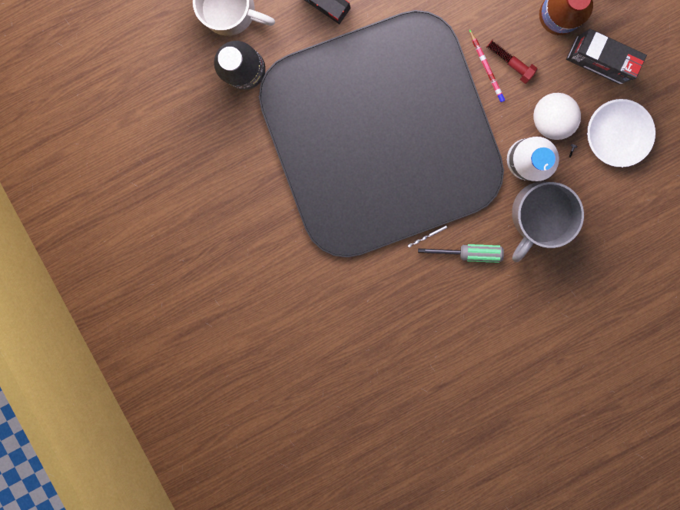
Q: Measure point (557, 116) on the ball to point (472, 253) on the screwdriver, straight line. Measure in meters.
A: 0.23 metres.
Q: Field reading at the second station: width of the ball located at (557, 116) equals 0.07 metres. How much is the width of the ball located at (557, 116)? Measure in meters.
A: 0.07 metres.
